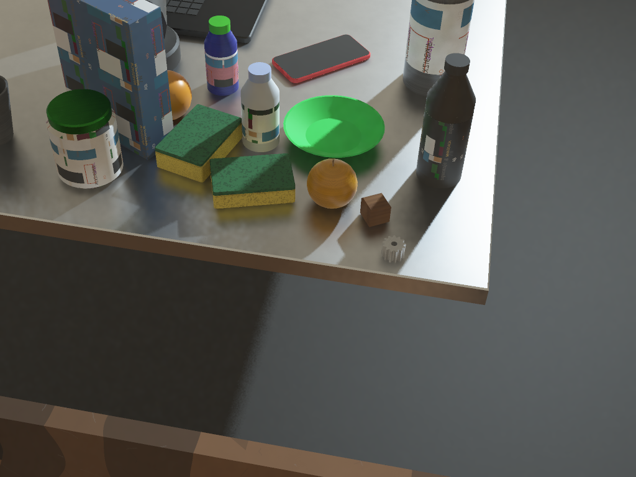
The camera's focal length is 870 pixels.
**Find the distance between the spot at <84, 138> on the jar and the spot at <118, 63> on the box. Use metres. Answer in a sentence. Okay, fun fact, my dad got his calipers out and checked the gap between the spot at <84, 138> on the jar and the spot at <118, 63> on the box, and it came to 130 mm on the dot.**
It's 0.13 metres, as stated.

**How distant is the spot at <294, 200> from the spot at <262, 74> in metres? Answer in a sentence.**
I get 0.208 metres.

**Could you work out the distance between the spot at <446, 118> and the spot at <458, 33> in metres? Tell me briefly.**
0.266 metres

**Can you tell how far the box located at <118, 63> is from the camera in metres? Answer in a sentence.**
The depth is 1.354 metres.

